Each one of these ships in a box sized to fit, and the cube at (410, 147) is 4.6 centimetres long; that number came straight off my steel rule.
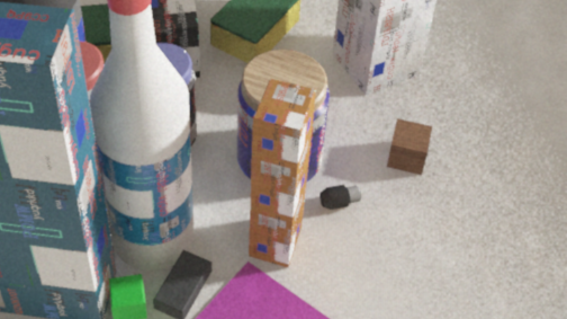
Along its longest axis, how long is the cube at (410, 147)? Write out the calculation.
True size ~ 4.6 cm (from the question)
There's nothing to calculate: the length is 4.6 cm.
